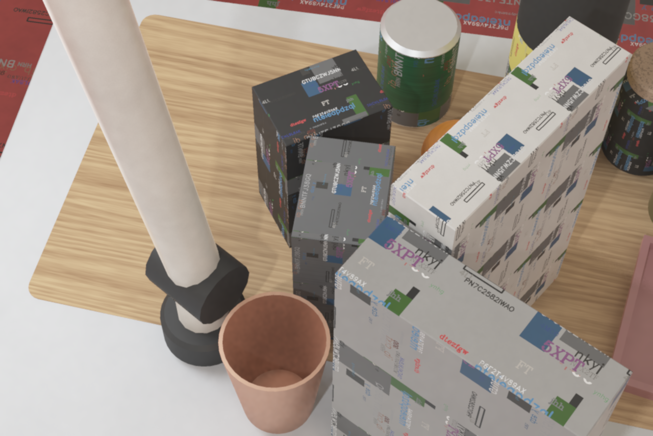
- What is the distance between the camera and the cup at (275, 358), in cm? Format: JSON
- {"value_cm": 99.2}
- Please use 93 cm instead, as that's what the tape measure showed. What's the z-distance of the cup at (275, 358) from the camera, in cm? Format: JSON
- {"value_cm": 93}
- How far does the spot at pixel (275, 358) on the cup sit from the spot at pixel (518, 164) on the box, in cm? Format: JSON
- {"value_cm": 30.4}
